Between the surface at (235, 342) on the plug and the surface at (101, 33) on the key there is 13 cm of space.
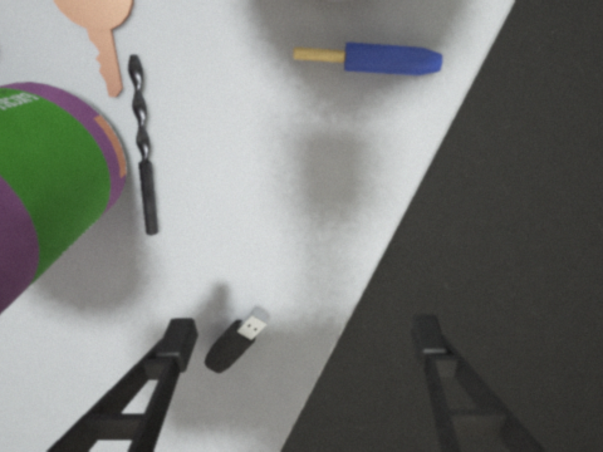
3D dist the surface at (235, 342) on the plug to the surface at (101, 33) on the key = 13 cm
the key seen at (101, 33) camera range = 13.9 cm
